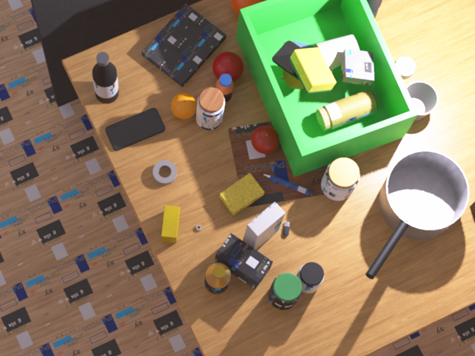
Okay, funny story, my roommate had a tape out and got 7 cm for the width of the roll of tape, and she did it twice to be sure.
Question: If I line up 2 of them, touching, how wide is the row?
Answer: 14 cm

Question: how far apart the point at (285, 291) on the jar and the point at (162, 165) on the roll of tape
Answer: 54 cm

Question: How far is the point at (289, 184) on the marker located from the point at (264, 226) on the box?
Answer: 27 cm

